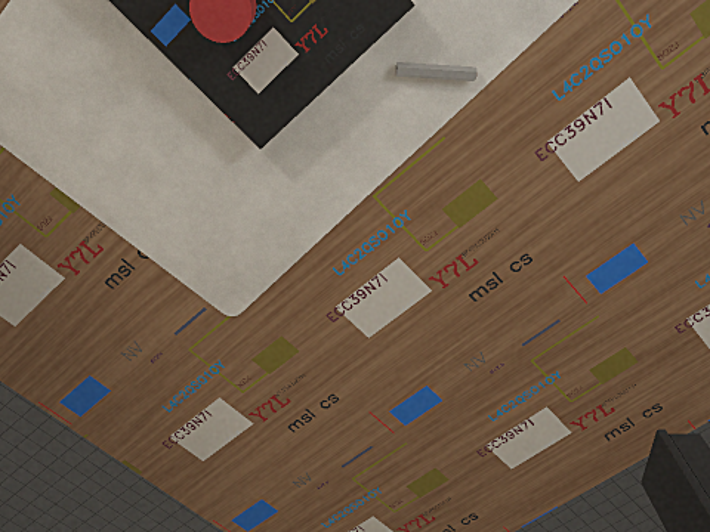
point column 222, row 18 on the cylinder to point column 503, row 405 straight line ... 36 cm.
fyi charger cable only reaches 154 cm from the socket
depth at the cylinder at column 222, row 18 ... 34 cm.
